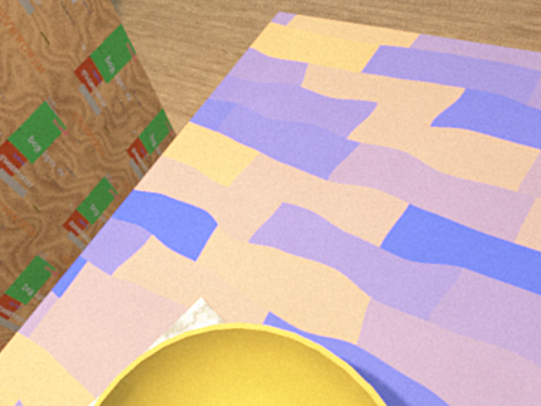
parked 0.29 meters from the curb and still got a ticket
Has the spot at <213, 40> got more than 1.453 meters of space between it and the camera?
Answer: yes
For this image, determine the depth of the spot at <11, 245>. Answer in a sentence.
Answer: The spot at <11, 245> sits 0.599 meters from the camera.
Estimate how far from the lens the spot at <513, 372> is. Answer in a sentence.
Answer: The camera is separated from the spot at <513, 372> by 0.243 meters.
